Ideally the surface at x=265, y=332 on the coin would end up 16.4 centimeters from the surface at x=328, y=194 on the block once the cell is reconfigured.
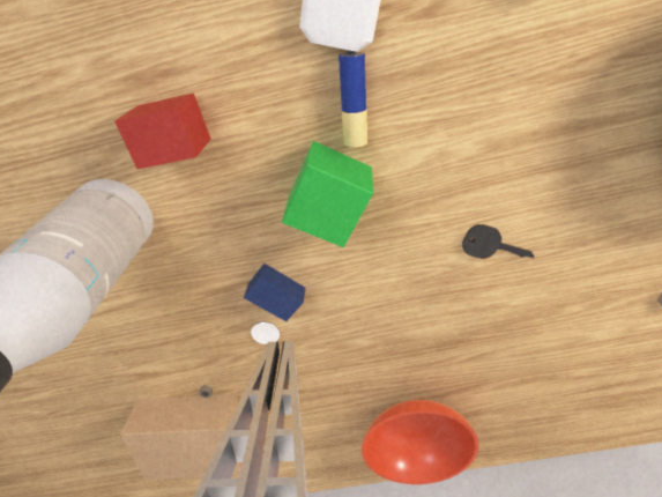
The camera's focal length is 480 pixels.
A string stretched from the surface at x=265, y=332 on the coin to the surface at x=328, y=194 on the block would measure 15 centimeters.
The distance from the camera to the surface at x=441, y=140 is 28.5 centimeters.
